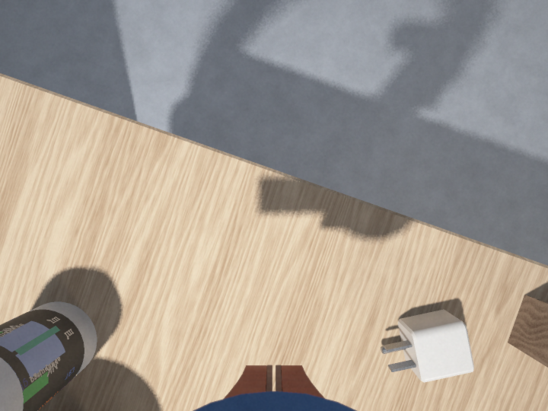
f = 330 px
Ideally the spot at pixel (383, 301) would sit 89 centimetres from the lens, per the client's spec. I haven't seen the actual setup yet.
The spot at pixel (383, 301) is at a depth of 22.2 centimetres.
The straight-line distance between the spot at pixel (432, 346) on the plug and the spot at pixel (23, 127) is 29.1 centimetres.
